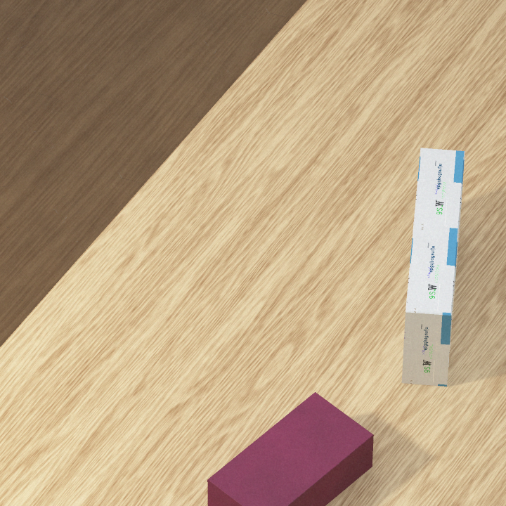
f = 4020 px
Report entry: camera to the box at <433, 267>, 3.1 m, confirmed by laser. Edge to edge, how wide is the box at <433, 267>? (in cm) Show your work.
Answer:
Distance ≈ 310.0 cm (given)
Opposite edges: (410, 265), (456, 268)
Apparent size = √((456 - 410)² + (268 - 265)²) = 46 px
True size = distance × apparent size / focal length = 310.0 × 46 / 4020 = 3.5 cm
